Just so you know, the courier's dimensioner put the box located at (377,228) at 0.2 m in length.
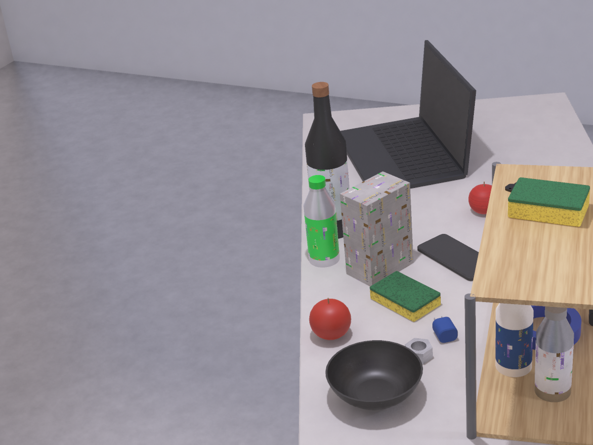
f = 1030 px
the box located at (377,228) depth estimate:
1.9 m
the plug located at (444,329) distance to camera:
1.8 m
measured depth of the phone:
2.1 m
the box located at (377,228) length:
0.2 m
